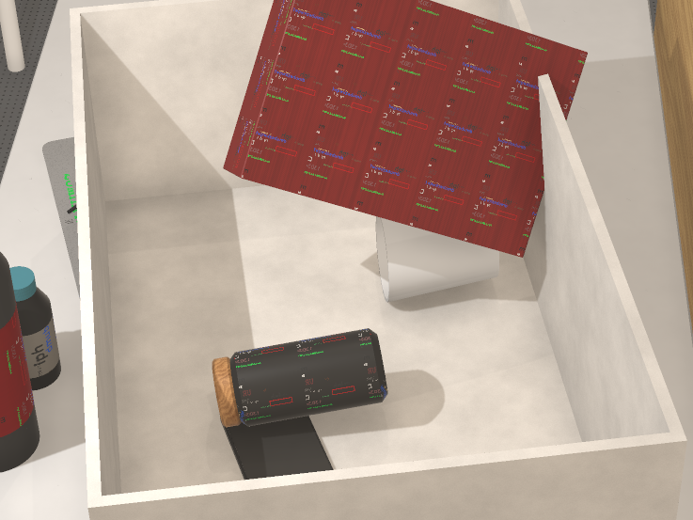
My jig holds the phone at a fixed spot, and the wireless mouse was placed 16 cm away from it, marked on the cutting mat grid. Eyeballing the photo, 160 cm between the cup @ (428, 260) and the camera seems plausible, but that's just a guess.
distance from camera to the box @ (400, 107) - 153 cm
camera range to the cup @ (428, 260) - 163 cm
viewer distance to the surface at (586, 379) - 150 cm
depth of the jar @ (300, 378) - 152 cm
